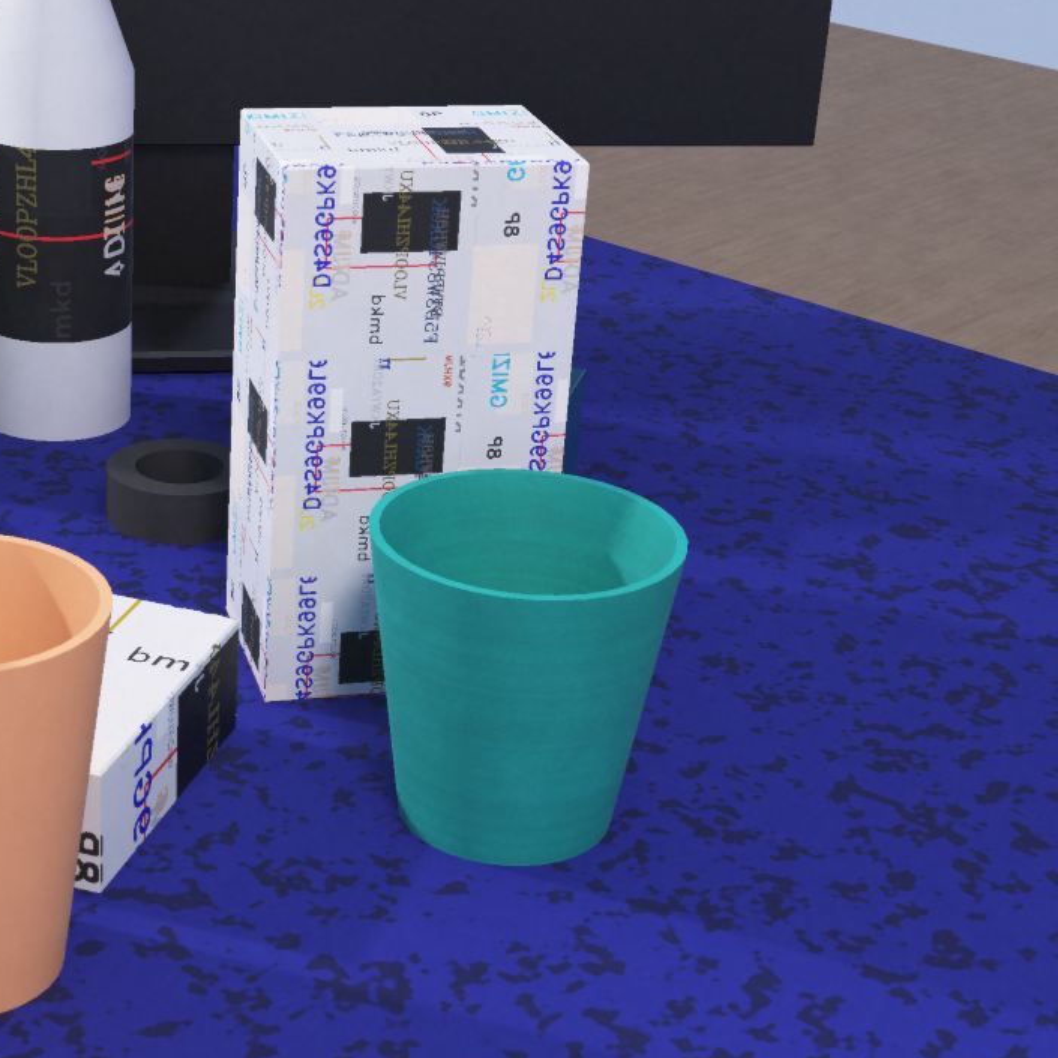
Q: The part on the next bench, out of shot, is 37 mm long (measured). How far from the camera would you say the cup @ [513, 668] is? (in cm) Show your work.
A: True size ≈ 11.2 cm
Opposite edges: (521, 470), (562, 859)
Size in the image = sqrt((562 - 521)^2 + (859 - 470)^2) = 391 px
Focal length ≈ 2400 px
Depth = focal length * true size / size in the image = 2400 * 11.2 / 391 = 68.7 cm
